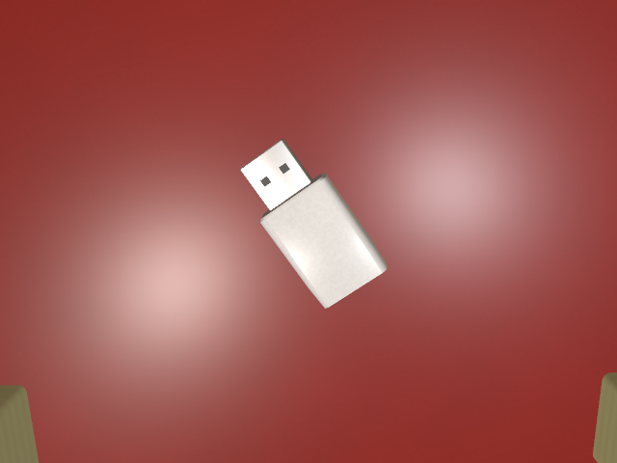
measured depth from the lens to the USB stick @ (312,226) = 122 mm.
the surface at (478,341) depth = 136 mm.
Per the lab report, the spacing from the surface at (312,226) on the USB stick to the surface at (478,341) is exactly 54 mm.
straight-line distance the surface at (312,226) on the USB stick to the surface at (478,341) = 54 mm.
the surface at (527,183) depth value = 127 mm.
